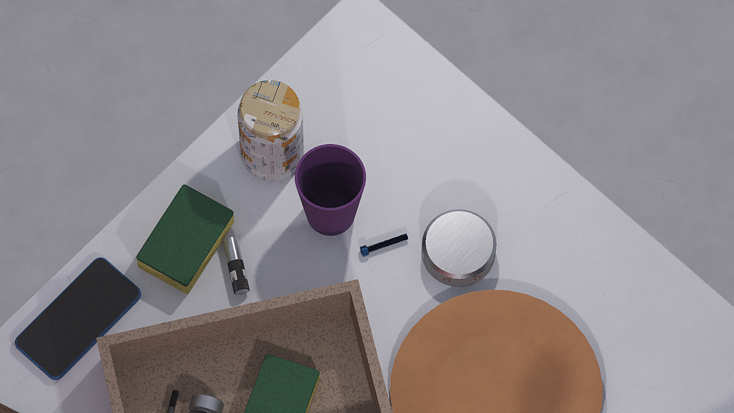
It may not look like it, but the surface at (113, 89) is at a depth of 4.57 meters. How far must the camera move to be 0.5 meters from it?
4.07 meters
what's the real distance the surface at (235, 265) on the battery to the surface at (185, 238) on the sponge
0.07 meters
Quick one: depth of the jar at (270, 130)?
3.73 meters
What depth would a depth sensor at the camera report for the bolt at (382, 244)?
3.82 meters
